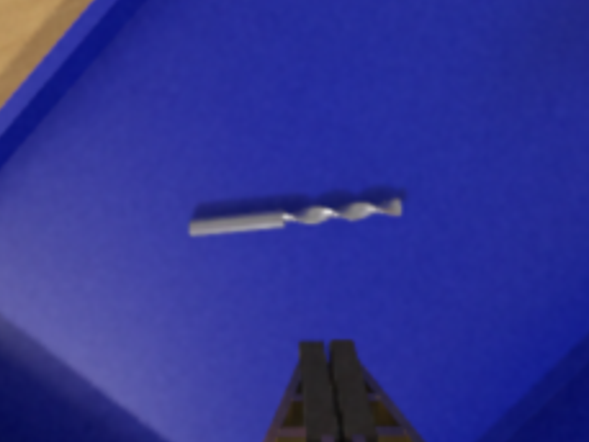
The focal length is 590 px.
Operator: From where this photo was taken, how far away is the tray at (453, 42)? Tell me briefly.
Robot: Looks like 0.174m.
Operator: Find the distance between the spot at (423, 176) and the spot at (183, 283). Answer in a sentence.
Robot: The distance is about 0.084m.
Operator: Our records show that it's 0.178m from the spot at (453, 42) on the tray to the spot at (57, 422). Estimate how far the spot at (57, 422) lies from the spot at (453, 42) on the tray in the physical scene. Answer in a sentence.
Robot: I'll go with the given 0.178m.
